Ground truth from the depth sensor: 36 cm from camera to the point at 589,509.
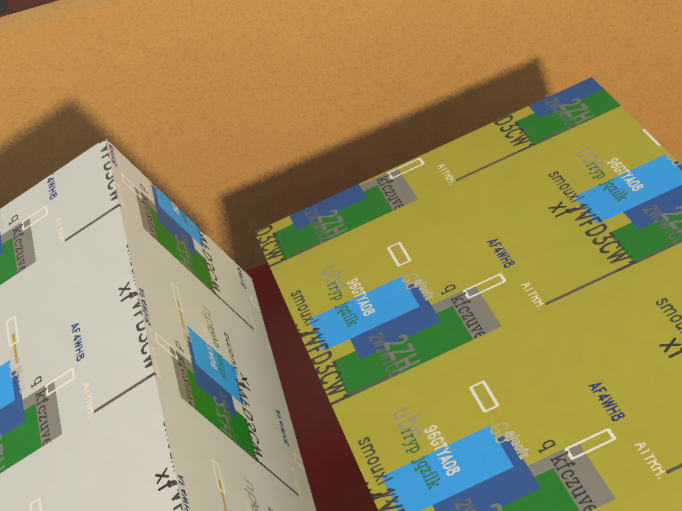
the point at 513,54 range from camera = 57 cm
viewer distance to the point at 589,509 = 36 cm
